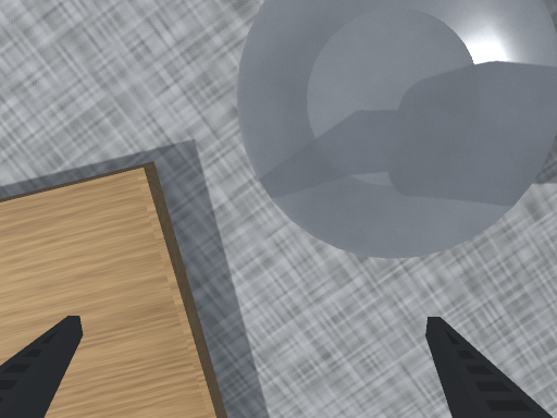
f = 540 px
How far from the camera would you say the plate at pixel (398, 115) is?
About 25.5 cm.
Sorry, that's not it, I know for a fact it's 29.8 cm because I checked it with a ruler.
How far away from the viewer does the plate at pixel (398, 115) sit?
29.8 cm.
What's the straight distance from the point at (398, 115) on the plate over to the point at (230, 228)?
About 11.3 cm.
